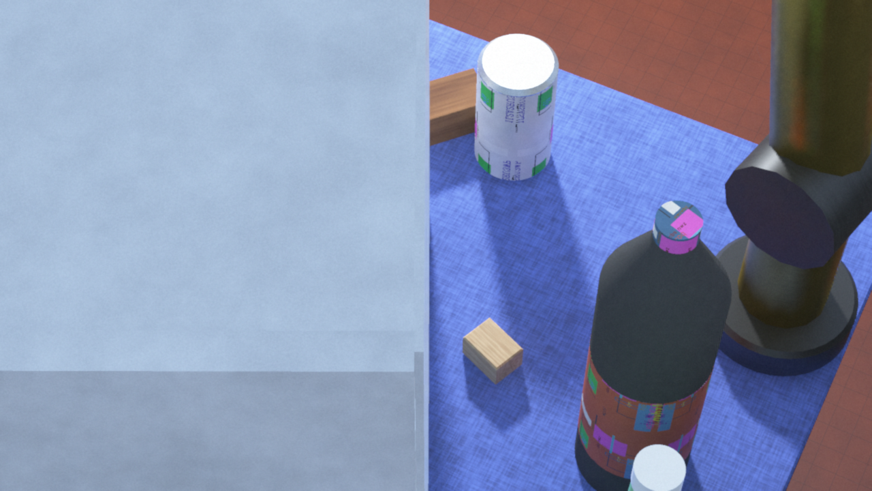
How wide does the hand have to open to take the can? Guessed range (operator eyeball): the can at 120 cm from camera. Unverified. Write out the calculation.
Distance from the camera ≈ 141.7 cm
Edge pixels: (476, 106), (554, 109)
Size in pixels = √((554 - 476)² + (109 - 106)²) = 78 px
Focal length ≈ 1730 px
Real size = distance from the camera × size in pixels / focal length = 141.7 × 78 / 1730 = 6.4 cm
